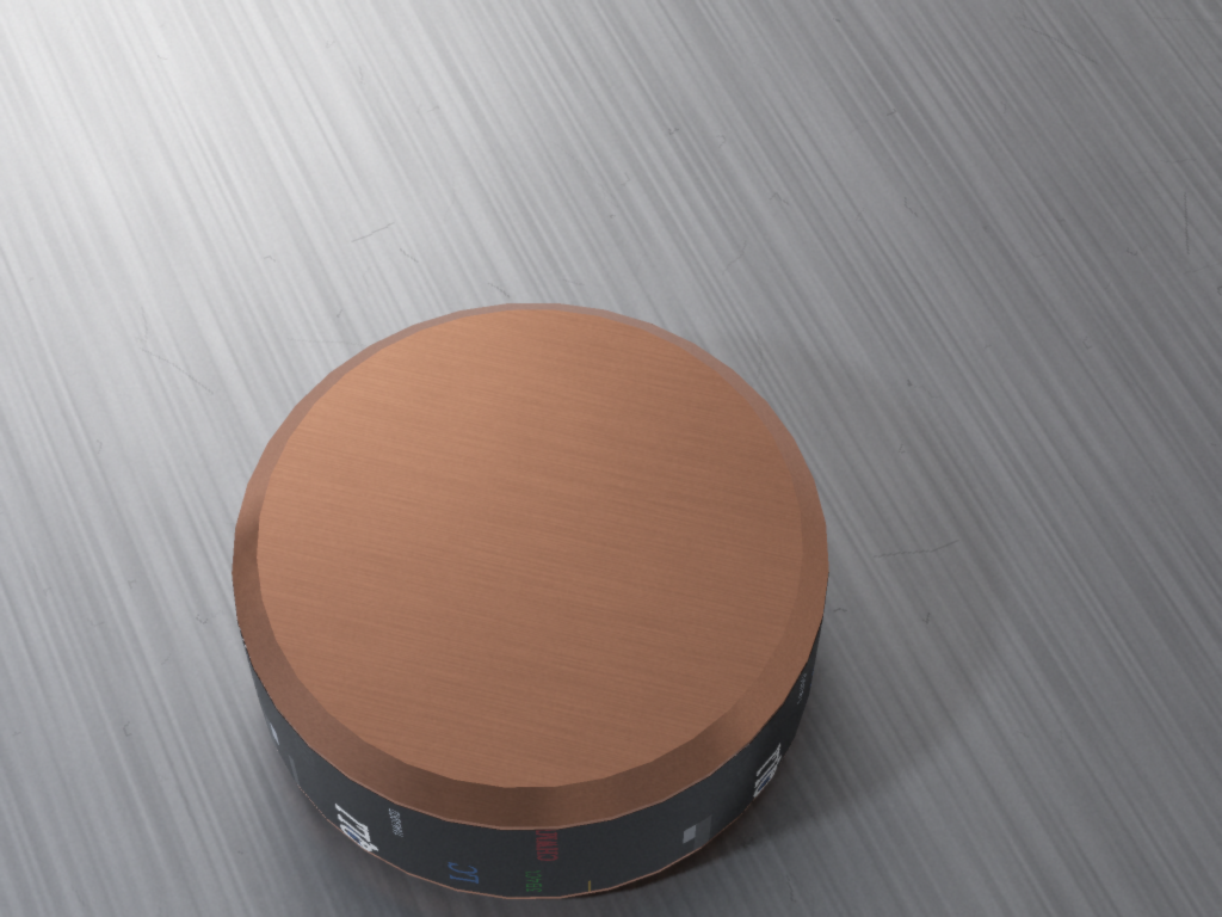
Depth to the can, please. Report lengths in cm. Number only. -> 33.6
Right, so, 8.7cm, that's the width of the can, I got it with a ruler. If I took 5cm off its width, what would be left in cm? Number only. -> 3.7
